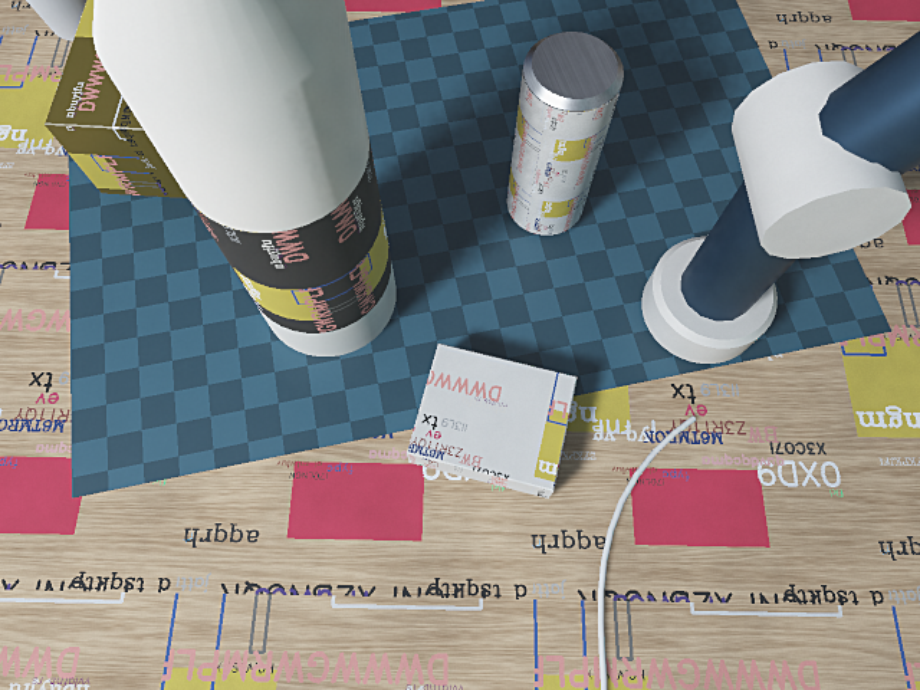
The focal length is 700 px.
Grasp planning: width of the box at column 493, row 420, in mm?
85 mm
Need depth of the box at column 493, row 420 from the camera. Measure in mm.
404 mm
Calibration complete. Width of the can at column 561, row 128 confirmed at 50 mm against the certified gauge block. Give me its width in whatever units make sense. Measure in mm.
50 mm
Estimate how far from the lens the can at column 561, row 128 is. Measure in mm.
370 mm
